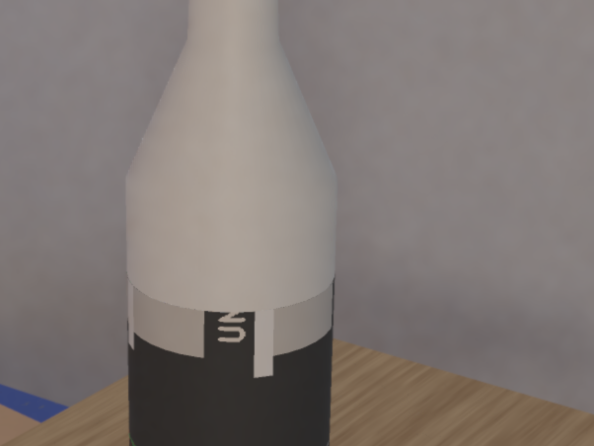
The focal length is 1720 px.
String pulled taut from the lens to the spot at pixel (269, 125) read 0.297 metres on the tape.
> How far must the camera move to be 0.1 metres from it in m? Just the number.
0.197
